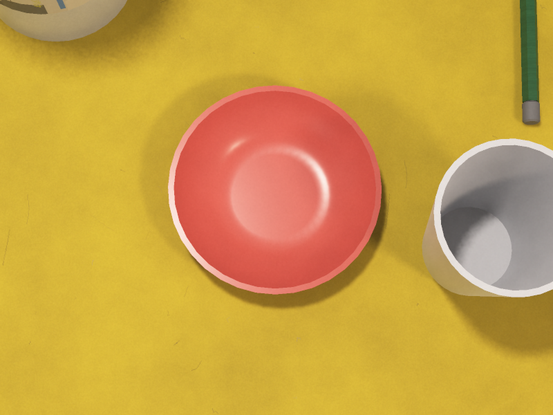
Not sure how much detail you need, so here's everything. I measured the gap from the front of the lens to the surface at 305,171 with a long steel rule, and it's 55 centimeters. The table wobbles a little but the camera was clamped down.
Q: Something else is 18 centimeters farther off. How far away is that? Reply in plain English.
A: That comes to 73 centimeters.
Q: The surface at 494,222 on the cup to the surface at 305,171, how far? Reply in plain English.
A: It comes to 10.7 centimeters.
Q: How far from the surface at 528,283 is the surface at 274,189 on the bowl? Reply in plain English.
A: It comes to 14.7 centimeters.
